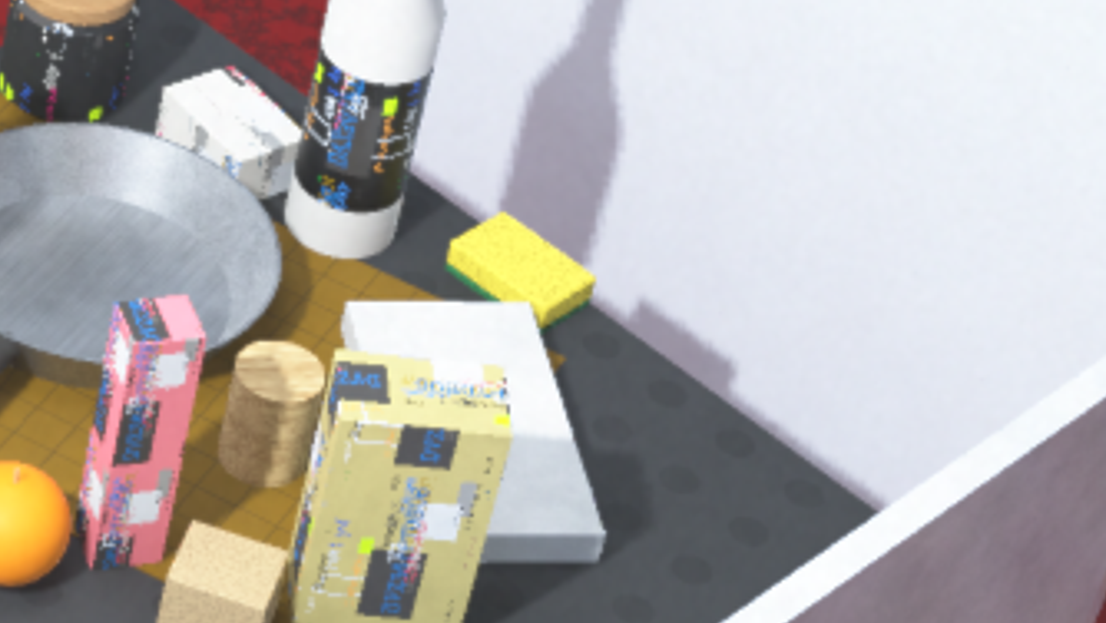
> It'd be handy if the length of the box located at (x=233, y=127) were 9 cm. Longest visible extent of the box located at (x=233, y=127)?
Probably 10 cm.
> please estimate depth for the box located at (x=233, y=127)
Roughly 266 cm.
